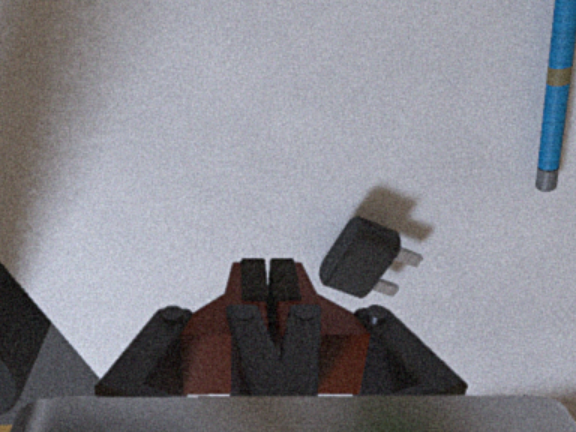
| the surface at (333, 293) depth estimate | 12 inches. |
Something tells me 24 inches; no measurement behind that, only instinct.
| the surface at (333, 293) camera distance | 12 inches. |
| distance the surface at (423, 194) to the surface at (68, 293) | 7.9 inches. |
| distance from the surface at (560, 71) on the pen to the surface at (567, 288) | 5.3 inches. |
